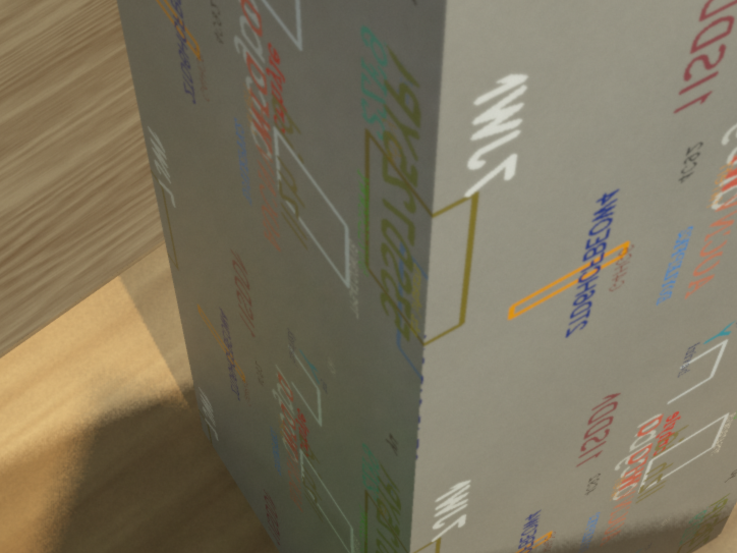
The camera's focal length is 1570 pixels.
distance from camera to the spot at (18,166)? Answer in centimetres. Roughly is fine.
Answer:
approx. 110 centimeters
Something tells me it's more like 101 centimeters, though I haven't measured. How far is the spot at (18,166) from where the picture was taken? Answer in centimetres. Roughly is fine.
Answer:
approx. 110 centimeters
